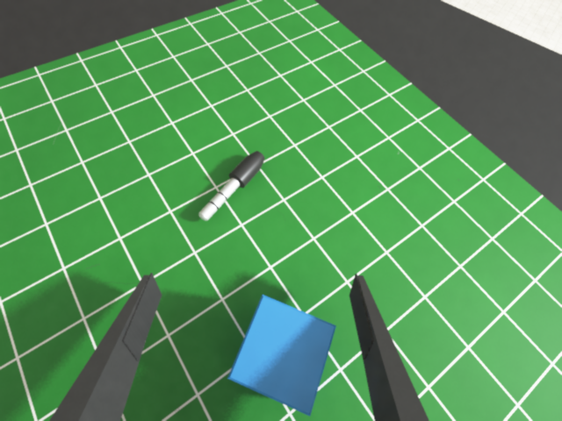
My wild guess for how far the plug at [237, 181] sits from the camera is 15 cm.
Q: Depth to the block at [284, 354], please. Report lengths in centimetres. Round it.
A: The distance between the lens and the block at [284, 354] is 11 cm.
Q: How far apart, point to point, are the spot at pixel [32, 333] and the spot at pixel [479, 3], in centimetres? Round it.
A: Going straight from the spot at pixel [32, 333] to the spot at pixel [479, 3] covers 197 cm.
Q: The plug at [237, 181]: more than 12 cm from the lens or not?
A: Yep
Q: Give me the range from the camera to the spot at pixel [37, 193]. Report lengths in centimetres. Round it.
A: The range from the camera to the spot at pixel [37, 193] is 17 cm.
